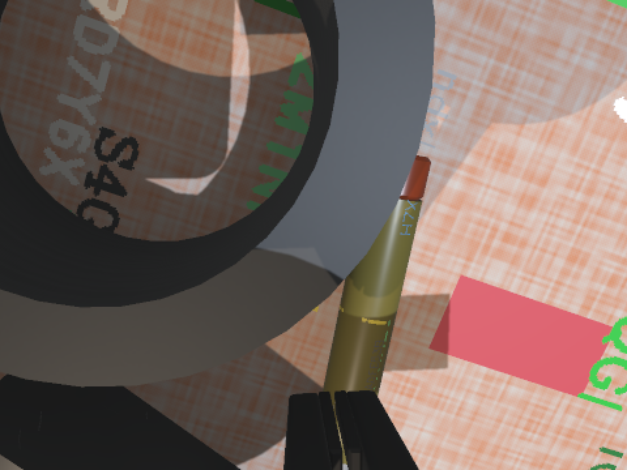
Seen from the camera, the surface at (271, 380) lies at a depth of 13 cm.
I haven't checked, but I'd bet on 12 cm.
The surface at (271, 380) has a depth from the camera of 13 cm.
